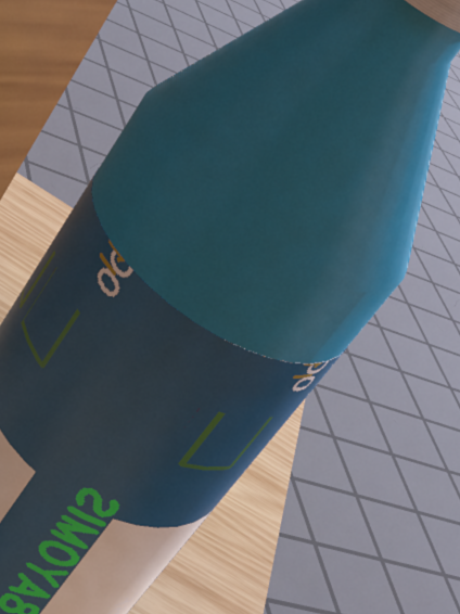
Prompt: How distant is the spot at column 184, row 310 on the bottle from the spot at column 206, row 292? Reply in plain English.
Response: Straight-line distance, the spot at column 184, row 310 on the bottle to the spot at column 206, row 292: 6 mm.

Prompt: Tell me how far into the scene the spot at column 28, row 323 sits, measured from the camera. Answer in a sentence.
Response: Measured from the camera, the spot at column 28, row 323 is 256 mm away.

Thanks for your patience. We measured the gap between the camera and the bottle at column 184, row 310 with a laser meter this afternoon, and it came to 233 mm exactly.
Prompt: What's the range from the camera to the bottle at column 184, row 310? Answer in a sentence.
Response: The distance from the camera to the bottle at column 184, row 310 is 233 mm.

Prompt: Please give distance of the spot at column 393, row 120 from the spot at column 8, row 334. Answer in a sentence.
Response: The Euclidean distance from the spot at column 393, row 120 to the spot at column 8, row 334 measures 93 mm.

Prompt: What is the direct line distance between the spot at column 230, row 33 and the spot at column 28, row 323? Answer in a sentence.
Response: Between the spot at column 230, row 33 and the spot at column 28, row 323, the distance is 512 mm.

